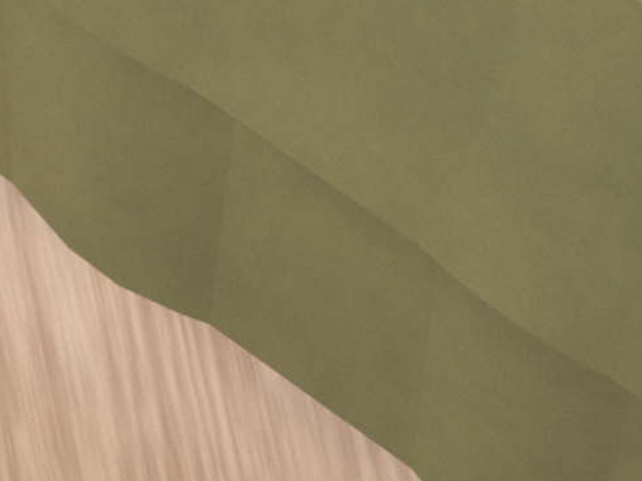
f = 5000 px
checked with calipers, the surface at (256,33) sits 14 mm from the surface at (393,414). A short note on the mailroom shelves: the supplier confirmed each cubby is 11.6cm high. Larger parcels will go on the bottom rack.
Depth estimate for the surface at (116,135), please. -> approx. 108.1cm
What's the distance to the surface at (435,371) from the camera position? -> approx. 107cm
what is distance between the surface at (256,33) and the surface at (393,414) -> It looks closer to 14cm, so I'd double-check that 14 mm.
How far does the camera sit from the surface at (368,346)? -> approx. 108.4cm
